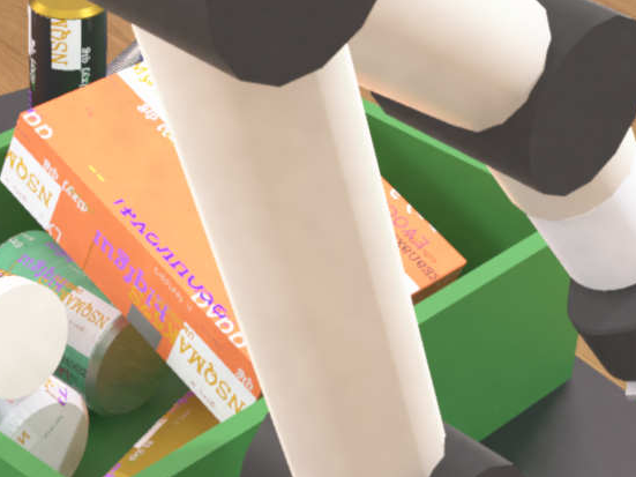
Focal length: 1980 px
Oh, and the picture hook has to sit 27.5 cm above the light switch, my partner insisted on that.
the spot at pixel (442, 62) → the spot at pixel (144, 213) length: 39.6 cm
